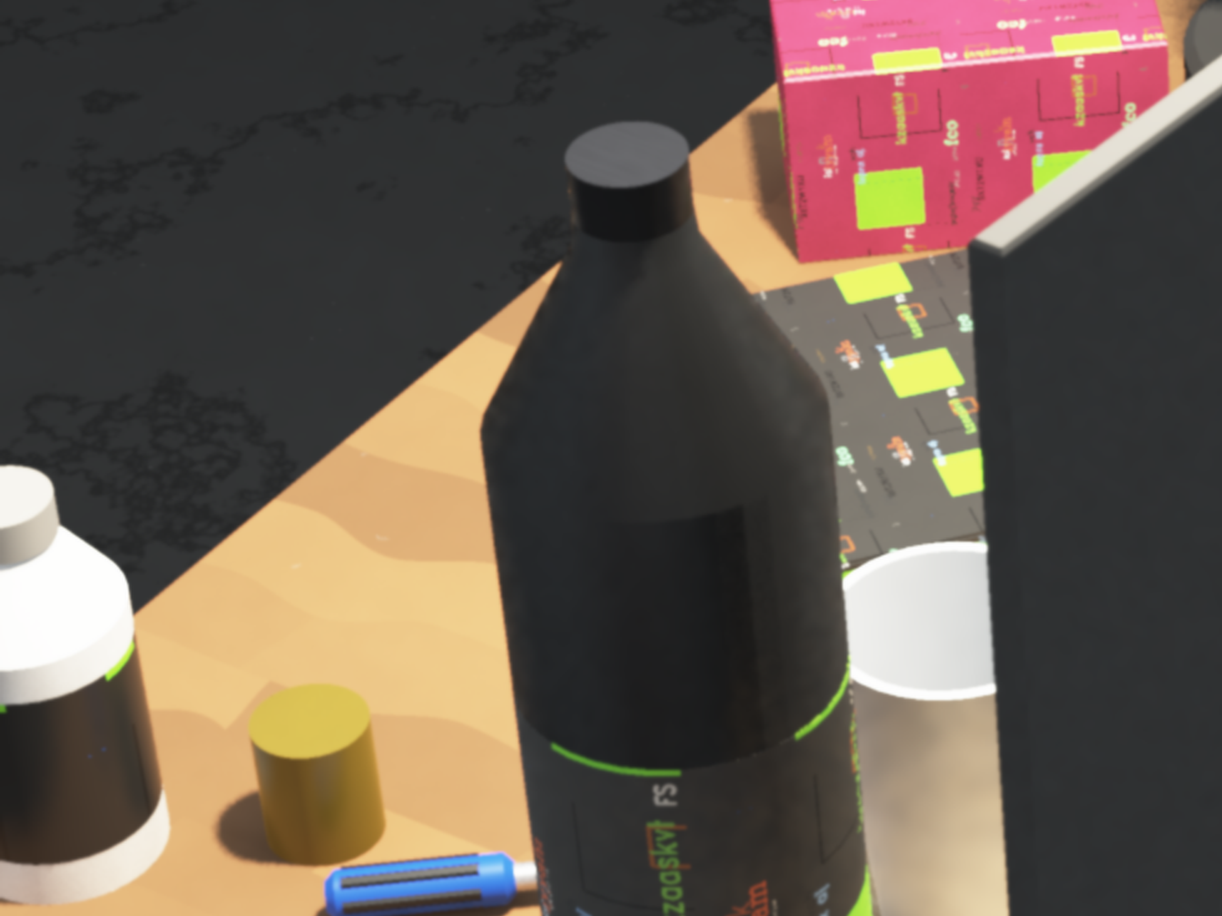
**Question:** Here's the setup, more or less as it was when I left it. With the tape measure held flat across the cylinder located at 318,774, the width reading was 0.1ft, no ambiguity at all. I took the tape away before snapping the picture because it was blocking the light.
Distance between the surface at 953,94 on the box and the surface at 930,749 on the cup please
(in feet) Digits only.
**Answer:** 1.1

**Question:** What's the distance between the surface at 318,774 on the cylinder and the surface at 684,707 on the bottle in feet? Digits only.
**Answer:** 0.7

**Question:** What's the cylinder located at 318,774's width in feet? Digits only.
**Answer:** 0.1

